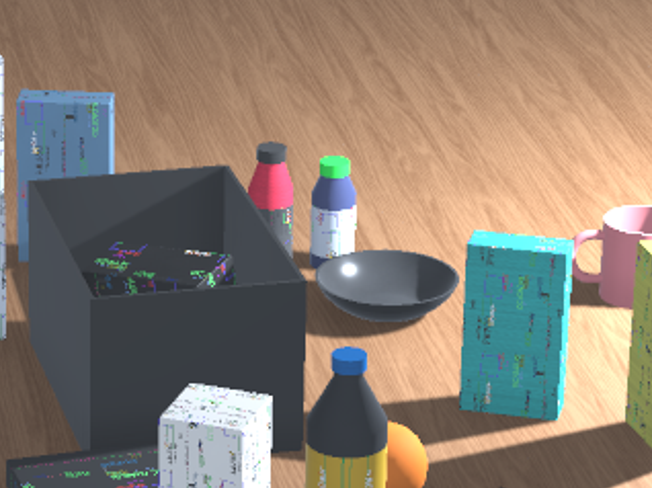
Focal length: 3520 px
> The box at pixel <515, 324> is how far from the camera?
3.27 m.
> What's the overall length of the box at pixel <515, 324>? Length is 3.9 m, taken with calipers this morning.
That 3.9 m doesn't fit this picture. I'd estimate 0.18 m.
